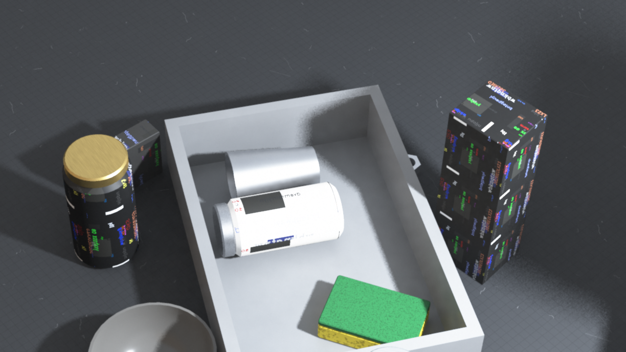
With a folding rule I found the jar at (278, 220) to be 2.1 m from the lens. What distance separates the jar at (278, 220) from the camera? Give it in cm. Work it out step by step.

Distance: about 210.0 cm (as stated)
There's nothing to calculate: the depth is 210.0 cm.
